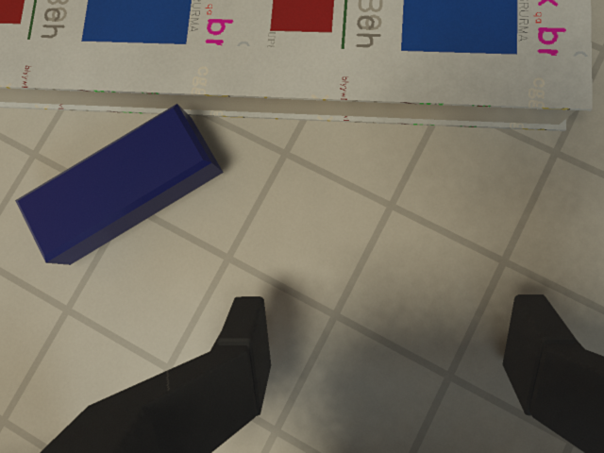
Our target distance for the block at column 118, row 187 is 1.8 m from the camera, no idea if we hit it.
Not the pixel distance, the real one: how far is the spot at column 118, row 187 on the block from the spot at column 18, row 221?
~0.041 m

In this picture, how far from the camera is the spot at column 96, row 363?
~0.133 m

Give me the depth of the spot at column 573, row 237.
~0.118 m

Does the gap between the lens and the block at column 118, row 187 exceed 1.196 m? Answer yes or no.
No

